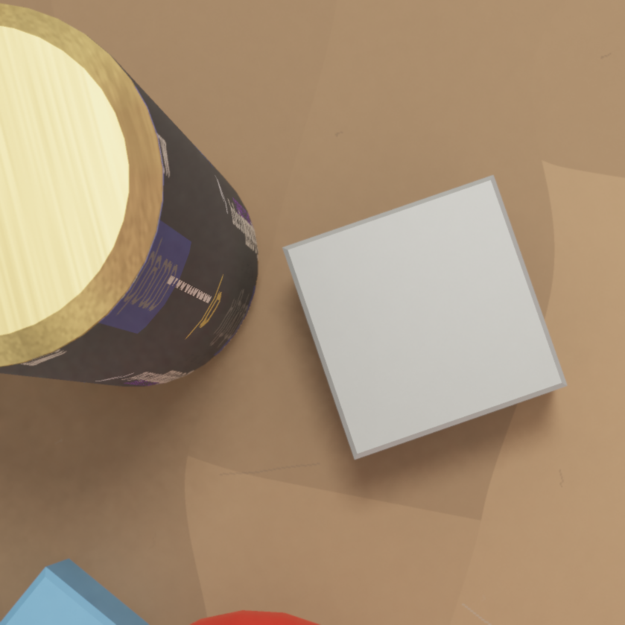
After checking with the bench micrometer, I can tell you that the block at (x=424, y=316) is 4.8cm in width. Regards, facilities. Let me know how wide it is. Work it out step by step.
Physical size ~ 4.8 cm (your figure)
There's nothing to calculate: the width is 4.8 cm.
